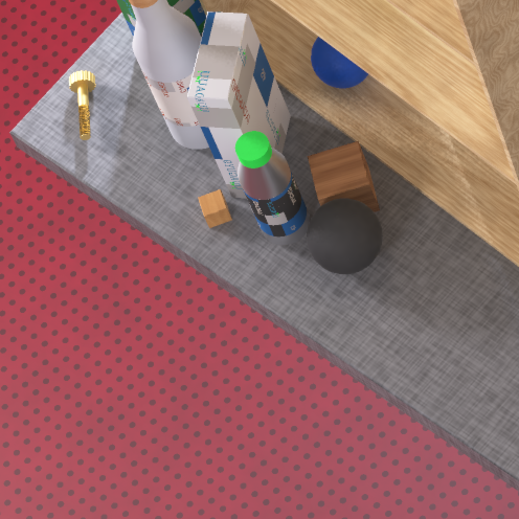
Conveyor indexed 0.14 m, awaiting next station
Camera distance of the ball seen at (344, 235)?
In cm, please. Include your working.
Real span ~ 6.6 cm
Edge pixels: (307, 235), (382, 235)
Span in pixels = 382 - 307 = 75 px
Focal length ~ 4480 px
Distance from the camera = focal length * real span / span in pixels = 4480 * 6.6 / 75 = 394.2 cm
